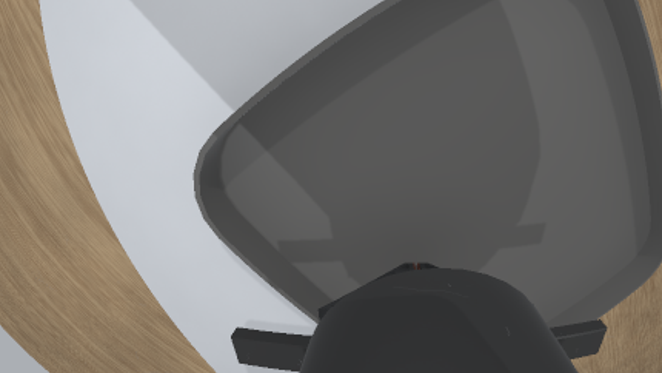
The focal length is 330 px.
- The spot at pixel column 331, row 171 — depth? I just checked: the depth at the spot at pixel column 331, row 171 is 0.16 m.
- 0.16 m
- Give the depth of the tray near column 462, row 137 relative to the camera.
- approximately 0.148 m
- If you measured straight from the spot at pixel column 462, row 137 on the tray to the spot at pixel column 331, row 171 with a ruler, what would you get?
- approximately 0.067 m
